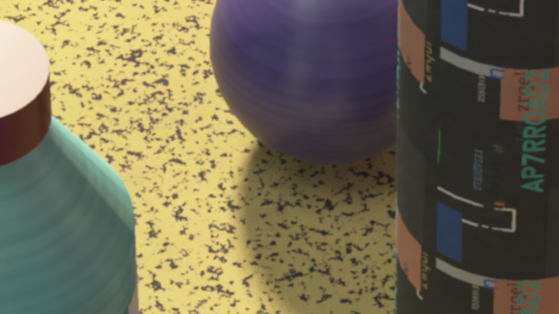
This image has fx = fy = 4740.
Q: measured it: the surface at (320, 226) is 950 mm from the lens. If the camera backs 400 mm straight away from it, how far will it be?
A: It works out to 1350 mm.
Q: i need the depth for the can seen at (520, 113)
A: 853 mm.
